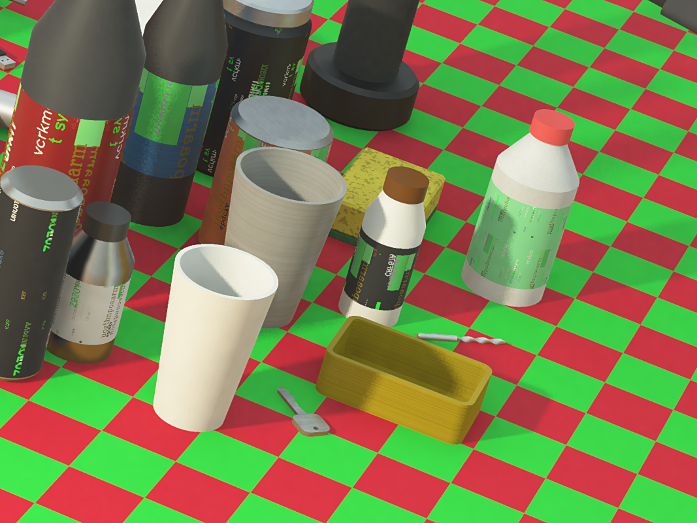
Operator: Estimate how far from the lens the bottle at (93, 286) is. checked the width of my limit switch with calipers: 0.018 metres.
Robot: 2.05 metres
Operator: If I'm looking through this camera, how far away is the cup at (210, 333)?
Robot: 2 metres
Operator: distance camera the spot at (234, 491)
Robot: 1.99 metres
